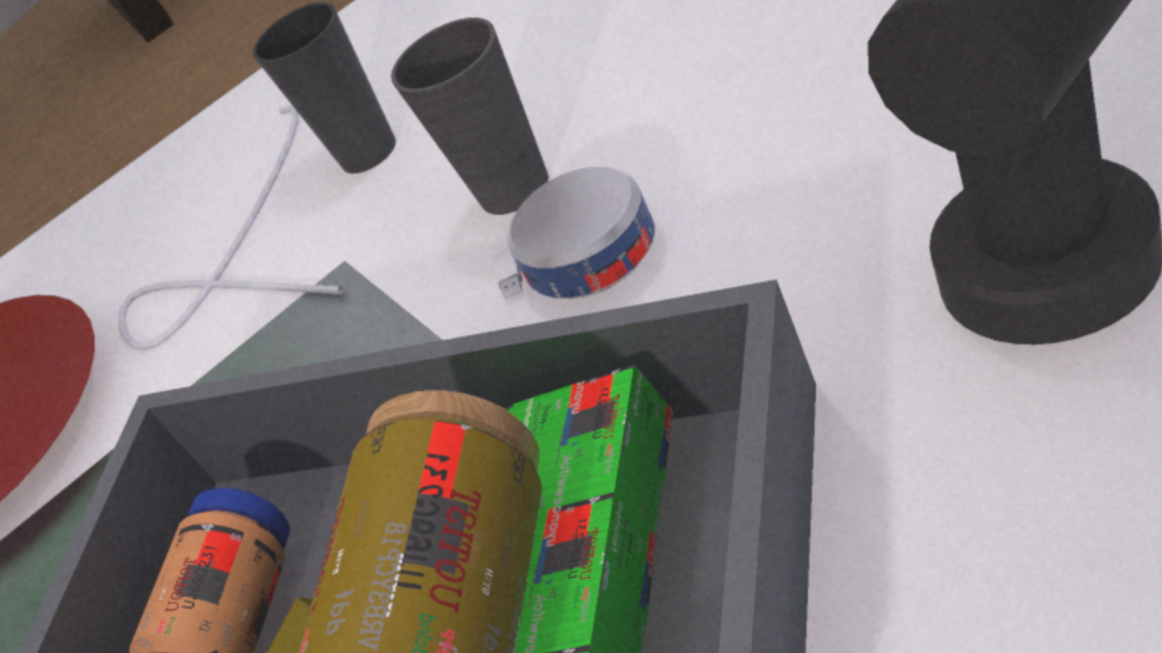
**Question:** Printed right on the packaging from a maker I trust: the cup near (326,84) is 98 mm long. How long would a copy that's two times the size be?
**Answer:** 196 mm

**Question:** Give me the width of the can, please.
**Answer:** 65 mm

